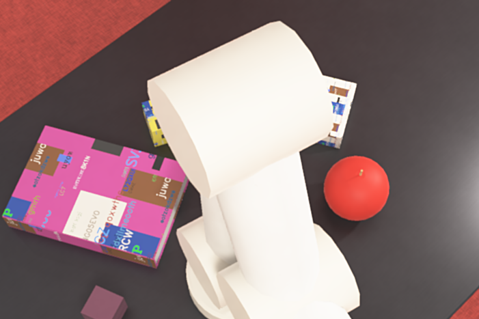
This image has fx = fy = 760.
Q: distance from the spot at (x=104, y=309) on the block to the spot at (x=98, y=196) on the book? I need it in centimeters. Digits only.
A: 13.9
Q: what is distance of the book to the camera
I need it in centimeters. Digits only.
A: 89.1
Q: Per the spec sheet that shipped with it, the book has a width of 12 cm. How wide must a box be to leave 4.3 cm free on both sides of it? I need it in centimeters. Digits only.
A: 20.6
